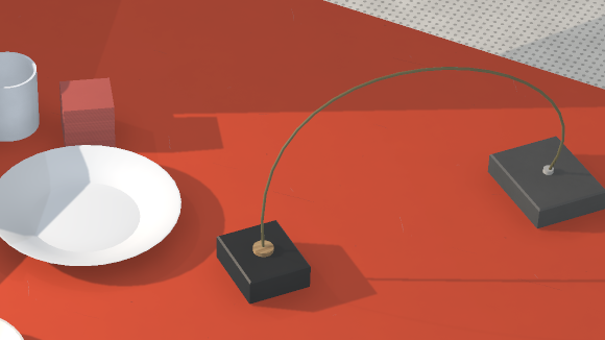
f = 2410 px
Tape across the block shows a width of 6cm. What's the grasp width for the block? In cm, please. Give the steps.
True size = 6.0 cm (your figure)
No estimate is needed, so the answer is 6.0 cm.
